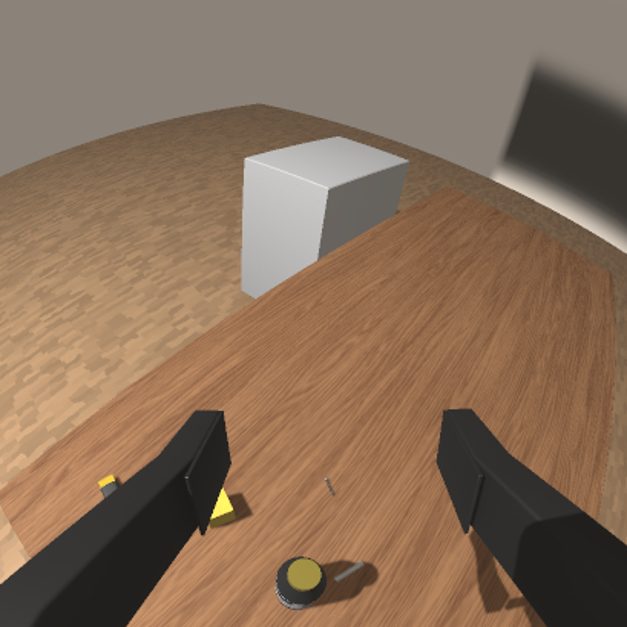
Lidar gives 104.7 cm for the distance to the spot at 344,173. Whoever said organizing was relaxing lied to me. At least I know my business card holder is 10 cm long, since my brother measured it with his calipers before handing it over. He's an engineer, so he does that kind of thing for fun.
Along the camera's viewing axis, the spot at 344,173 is 104.7 cm out.
